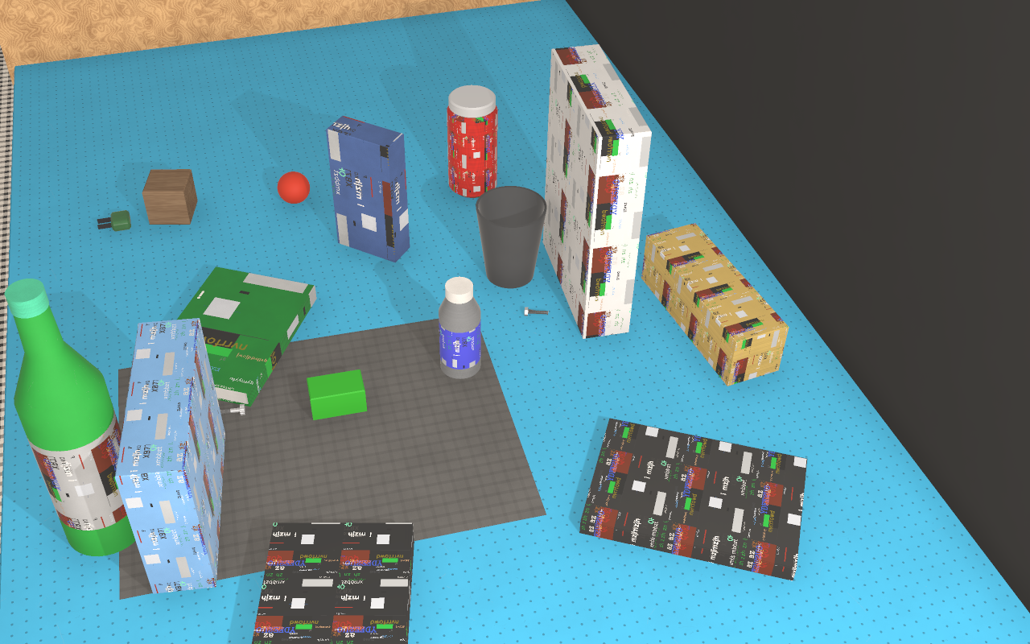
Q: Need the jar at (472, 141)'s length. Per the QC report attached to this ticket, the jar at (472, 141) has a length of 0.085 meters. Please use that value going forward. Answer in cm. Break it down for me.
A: Real size = 8.5 cm (your figure)
So the length is 8.5 cm.
